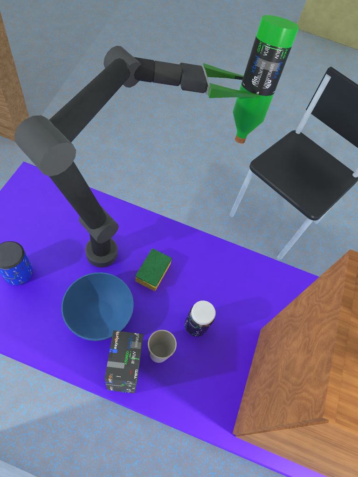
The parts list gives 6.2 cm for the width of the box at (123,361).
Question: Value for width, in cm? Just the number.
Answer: 6.2

